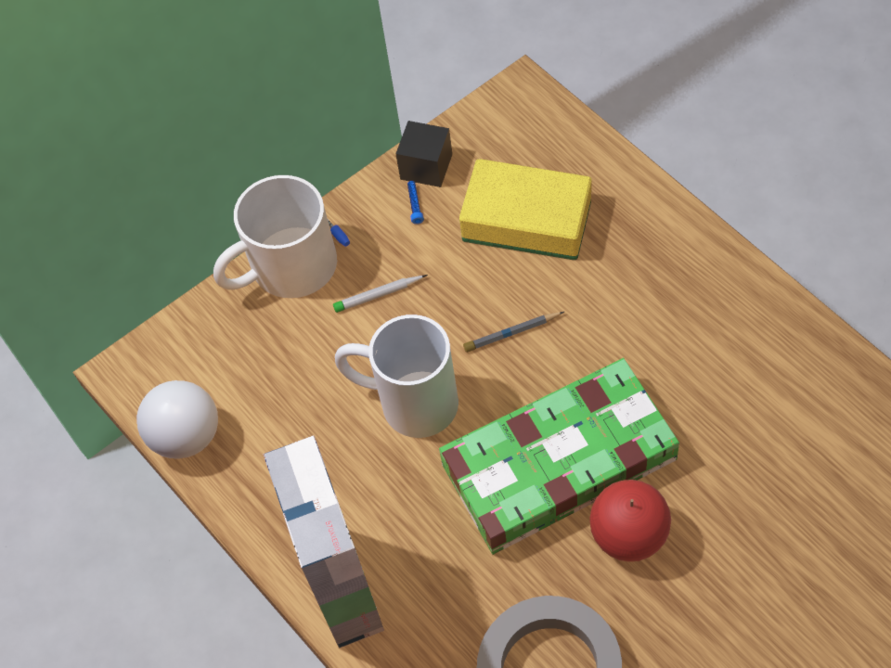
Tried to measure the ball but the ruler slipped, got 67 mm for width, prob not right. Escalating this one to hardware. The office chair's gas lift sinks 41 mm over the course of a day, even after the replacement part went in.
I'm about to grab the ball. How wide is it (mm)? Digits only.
64

